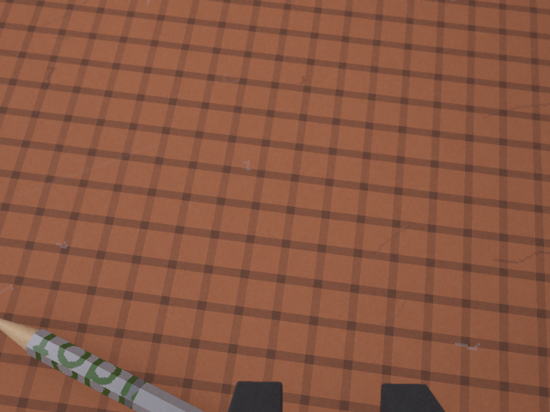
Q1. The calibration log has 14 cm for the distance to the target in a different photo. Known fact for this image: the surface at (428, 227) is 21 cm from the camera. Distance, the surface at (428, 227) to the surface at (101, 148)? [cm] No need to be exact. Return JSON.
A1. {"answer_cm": 13}

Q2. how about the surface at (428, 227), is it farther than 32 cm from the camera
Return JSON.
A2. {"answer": false}

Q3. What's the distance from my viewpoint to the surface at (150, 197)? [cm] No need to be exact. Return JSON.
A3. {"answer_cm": 21}

